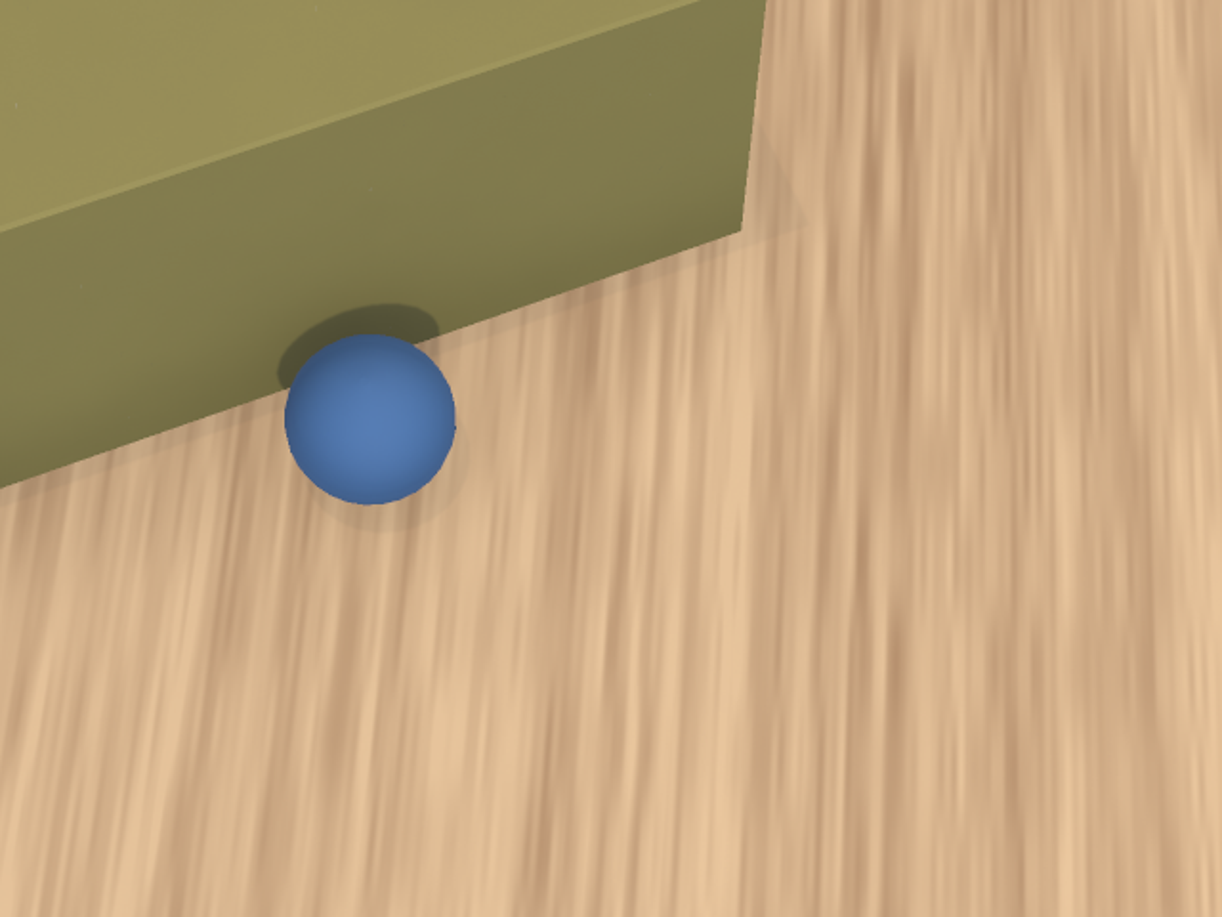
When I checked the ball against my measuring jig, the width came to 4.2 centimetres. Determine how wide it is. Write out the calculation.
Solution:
Physical span = 4.2 cm (as stated)
There's nothing to calculate: the width is 4.2 cm.
